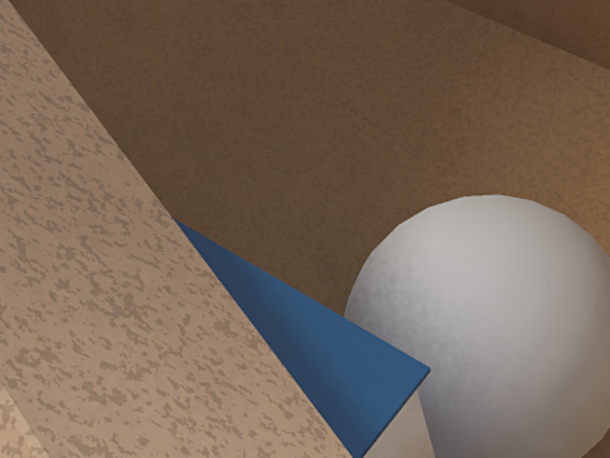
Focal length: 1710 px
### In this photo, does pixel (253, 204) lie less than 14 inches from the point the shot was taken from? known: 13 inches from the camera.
Yes.

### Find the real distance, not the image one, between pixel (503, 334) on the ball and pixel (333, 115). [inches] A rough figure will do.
3

